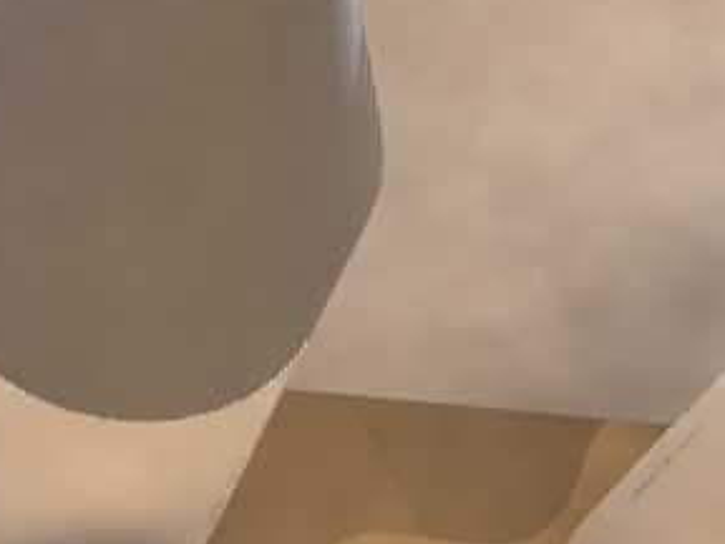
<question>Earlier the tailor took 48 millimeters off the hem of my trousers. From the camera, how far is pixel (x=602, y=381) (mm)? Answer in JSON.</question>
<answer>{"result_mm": 478}</answer>
